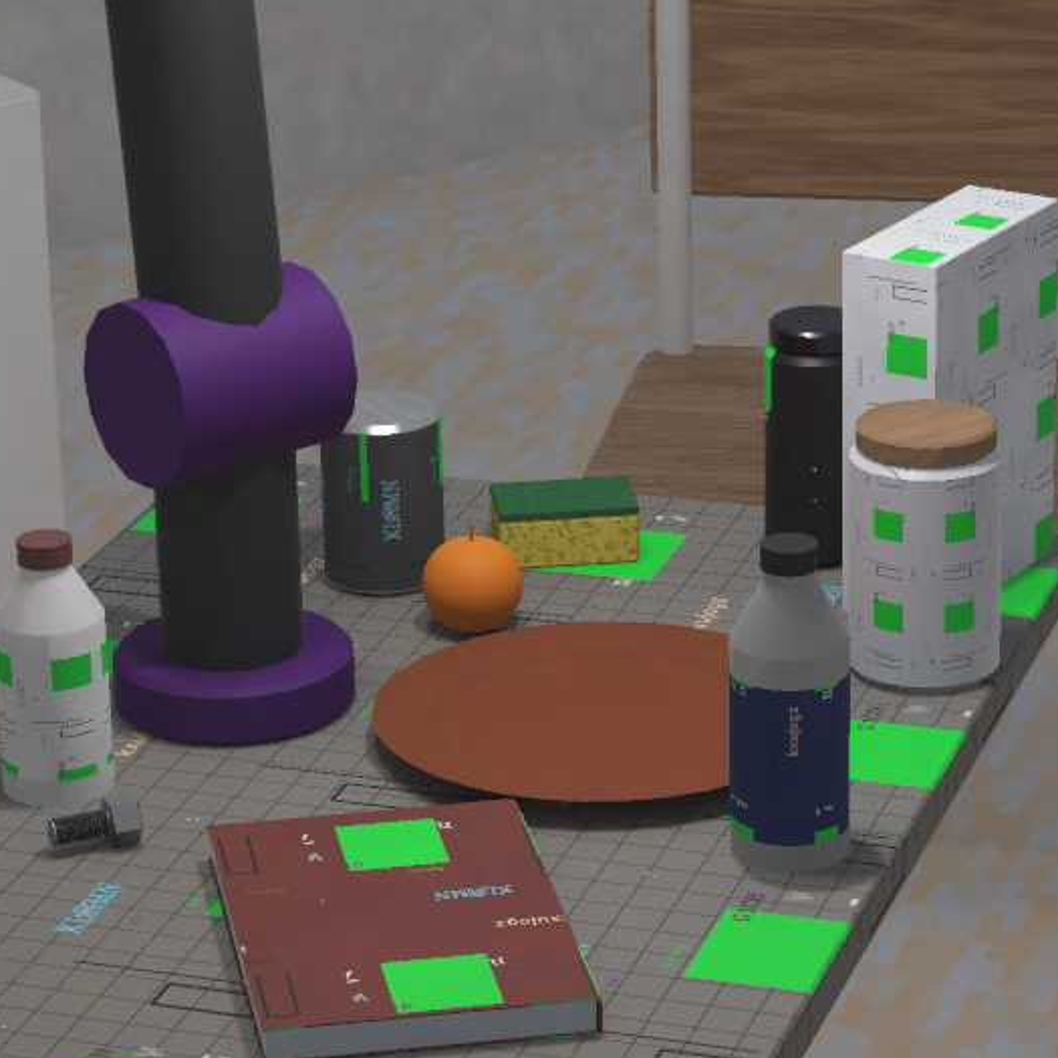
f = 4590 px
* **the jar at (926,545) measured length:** 0.17 m
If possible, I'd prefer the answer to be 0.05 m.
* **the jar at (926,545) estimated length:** 0.17 m
